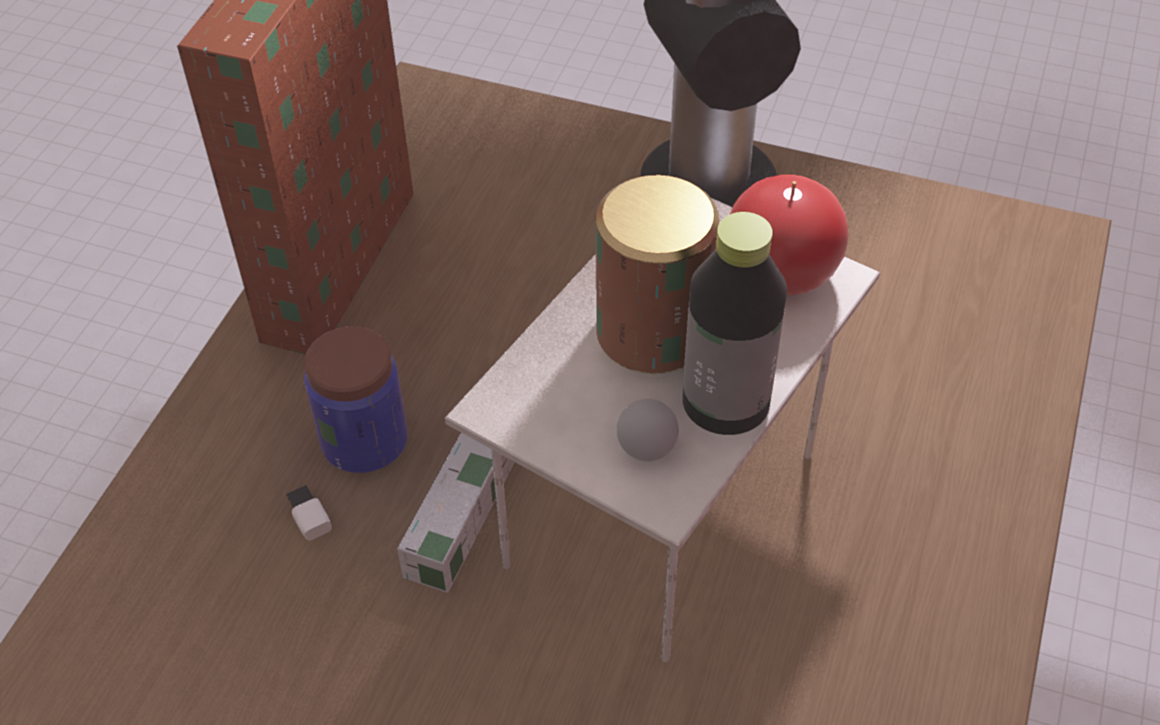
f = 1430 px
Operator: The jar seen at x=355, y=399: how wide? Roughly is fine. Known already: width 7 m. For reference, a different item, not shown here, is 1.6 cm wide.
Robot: Roughly 7 cm. The 7 m figure must have the wrong number or unit.
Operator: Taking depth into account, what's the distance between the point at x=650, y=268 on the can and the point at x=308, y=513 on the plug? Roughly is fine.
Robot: I get 37 cm.
